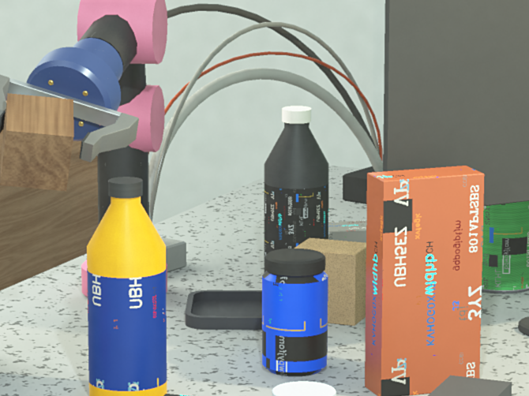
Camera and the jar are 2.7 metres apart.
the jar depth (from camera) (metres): 2.7
